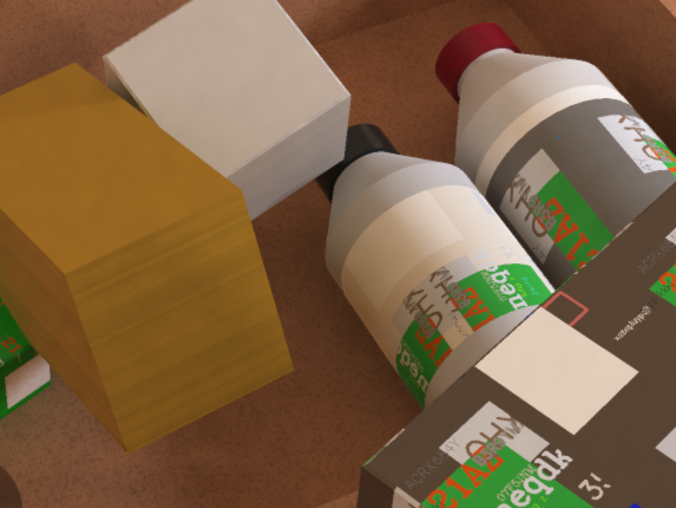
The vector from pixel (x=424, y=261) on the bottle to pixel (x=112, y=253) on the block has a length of 13 cm.
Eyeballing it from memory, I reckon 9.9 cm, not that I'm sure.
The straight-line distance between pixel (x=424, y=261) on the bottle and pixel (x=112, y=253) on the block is 13 cm.
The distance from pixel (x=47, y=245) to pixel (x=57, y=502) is 11.2 cm.
